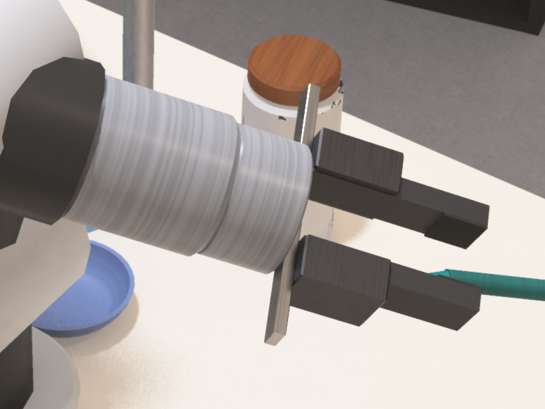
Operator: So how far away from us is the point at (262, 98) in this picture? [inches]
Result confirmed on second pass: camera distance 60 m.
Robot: About 60 inches, going by the photo. Is 60 m a typo?
